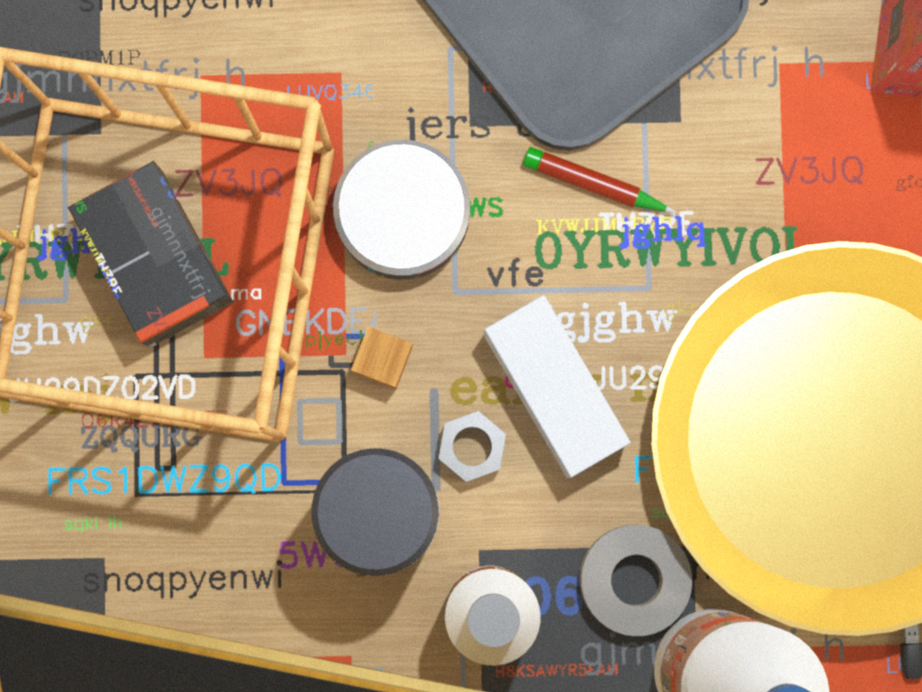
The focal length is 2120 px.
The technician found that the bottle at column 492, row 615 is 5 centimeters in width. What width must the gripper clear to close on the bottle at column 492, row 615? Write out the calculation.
Physical size = 5.0 cm, as given
Answer: 5.0 cm
